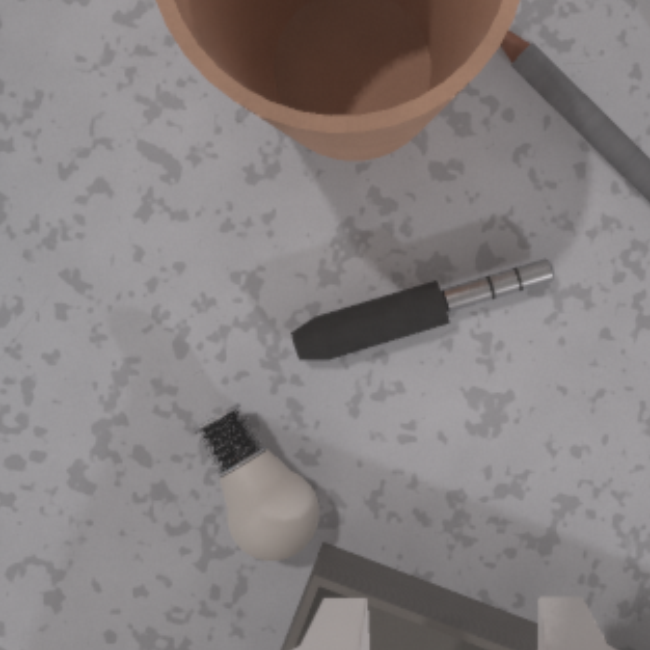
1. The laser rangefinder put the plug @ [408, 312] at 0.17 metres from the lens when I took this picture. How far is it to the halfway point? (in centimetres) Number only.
8.5
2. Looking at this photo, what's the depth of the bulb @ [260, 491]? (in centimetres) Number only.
16.5
